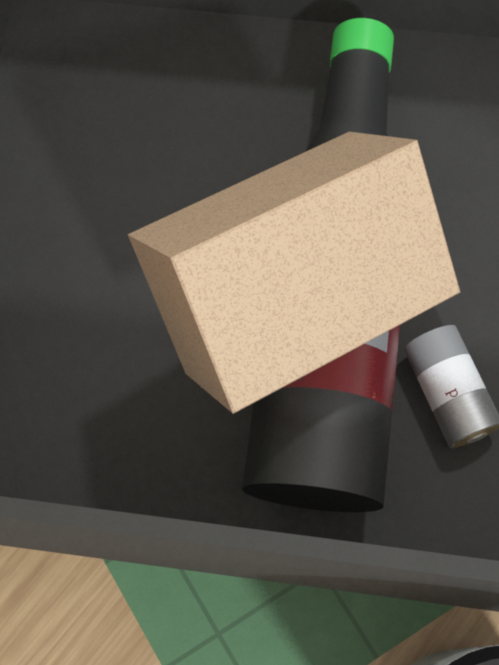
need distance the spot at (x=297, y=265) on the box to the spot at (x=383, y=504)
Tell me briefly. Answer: About 11.8 cm, straight-line.
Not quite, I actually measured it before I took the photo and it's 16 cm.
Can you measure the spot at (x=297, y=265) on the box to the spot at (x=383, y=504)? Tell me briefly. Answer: The stated value is 16 cm.
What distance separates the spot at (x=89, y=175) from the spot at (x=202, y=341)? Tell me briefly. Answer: Straight line: 25.7 cm.
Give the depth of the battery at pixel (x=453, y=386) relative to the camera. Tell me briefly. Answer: The camera is 58.6 cm from the battery at pixel (x=453, y=386).
